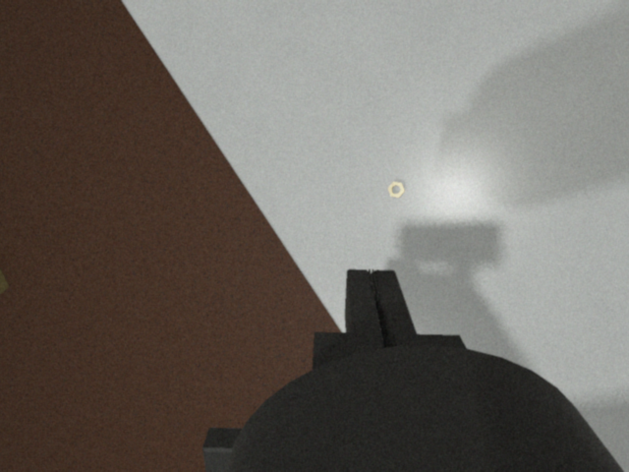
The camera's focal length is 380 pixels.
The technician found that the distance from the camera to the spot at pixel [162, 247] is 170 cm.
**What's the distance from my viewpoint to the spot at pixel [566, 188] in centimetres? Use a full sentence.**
Relative to the camera, the spot at pixel [566, 188] sits at a depth of 27 cm.

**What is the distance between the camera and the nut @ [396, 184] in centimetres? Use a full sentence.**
The z-distance from the camera to the nut @ [396, 184] is 31 cm.

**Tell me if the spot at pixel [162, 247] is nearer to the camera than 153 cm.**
No

